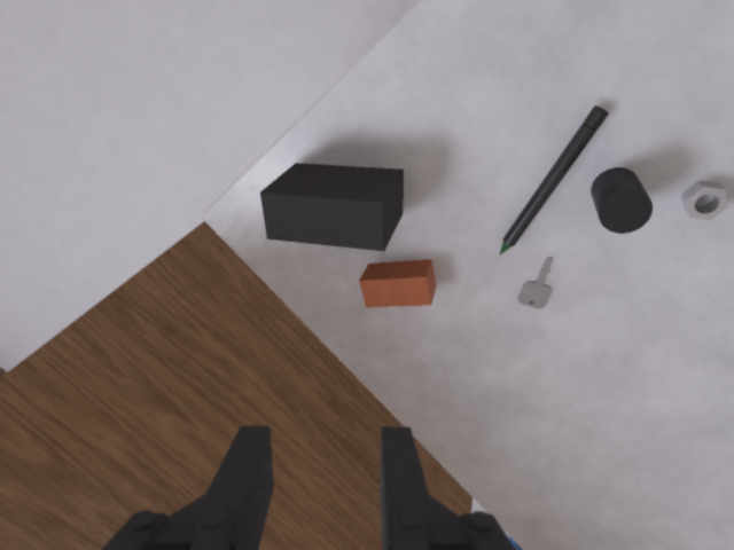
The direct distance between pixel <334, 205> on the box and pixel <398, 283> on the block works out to 11.2 centimetres.
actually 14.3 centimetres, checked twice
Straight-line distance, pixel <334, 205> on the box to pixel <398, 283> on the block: 14.3 centimetres.
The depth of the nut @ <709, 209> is 47.4 centimetres.
